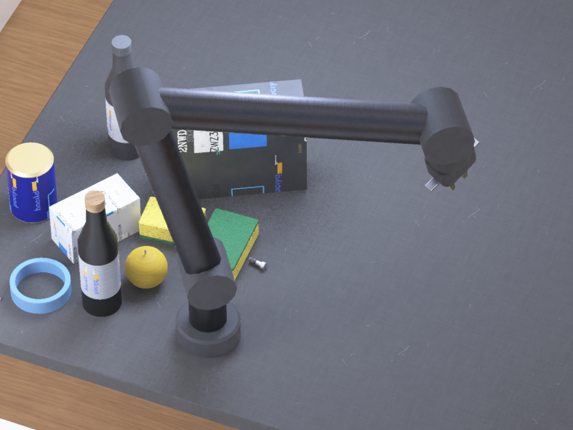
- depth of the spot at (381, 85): 5.57 metres
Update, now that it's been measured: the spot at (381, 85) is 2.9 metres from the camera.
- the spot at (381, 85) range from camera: 2.9 metres
